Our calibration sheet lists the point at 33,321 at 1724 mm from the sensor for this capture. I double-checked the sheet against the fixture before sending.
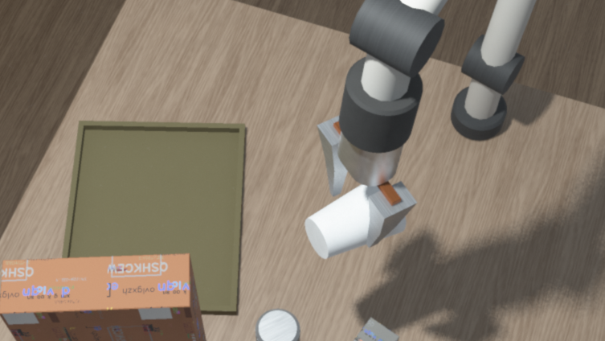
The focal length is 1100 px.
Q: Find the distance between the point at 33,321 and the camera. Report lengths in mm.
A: It's 1724 mm away.
